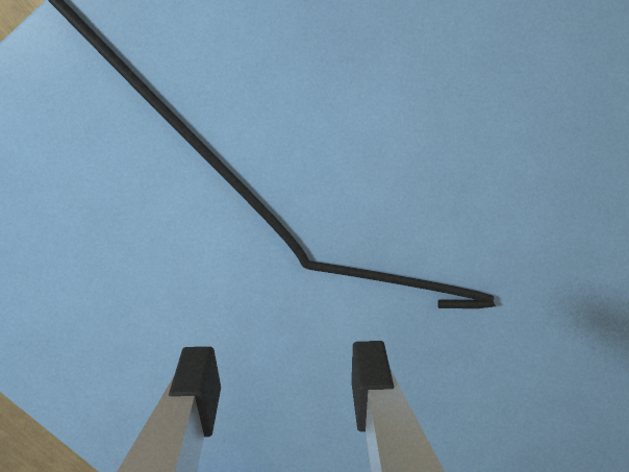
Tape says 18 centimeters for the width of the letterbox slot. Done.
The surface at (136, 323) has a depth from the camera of 33.3 centimeters.
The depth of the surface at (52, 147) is 28 centimeters.
